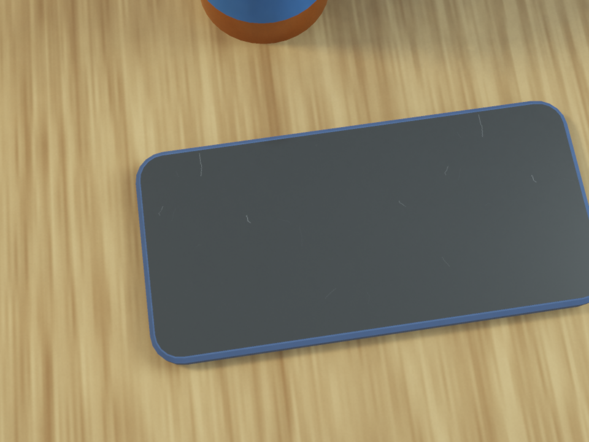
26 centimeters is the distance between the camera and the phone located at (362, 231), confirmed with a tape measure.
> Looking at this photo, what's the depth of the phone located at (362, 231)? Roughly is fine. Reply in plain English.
26 centimeters from the camera.
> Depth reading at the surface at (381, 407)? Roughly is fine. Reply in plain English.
It's 25 centimeters away.
